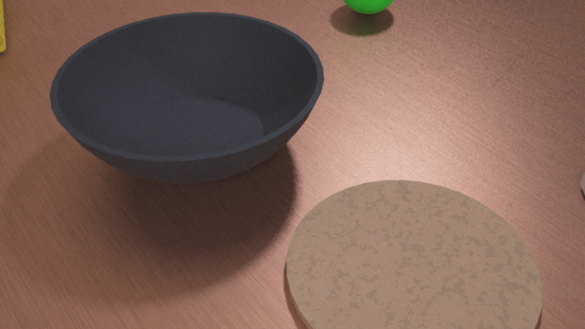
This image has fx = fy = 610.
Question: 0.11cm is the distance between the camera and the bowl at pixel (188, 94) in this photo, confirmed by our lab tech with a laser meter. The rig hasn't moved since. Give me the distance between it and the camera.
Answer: 0.11cm can't be right. It looks like about 32.7cm.

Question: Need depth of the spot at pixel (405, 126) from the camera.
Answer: 31.5cm

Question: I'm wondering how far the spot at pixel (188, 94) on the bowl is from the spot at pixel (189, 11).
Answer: 10.8cm

